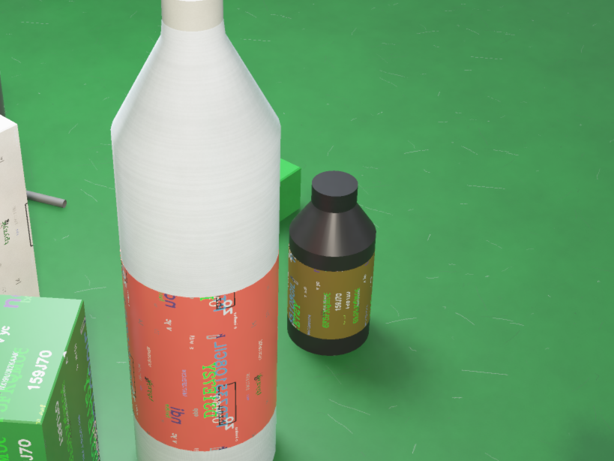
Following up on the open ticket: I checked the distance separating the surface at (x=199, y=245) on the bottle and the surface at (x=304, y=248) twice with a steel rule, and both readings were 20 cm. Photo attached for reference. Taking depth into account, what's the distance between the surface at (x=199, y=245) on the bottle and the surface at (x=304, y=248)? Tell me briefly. According to the information above, 20 cm.
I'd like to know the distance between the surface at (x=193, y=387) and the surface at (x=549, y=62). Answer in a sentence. It comes to 71.3 cm.
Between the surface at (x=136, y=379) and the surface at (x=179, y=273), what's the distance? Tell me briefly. Straight line: 11.1 cm.
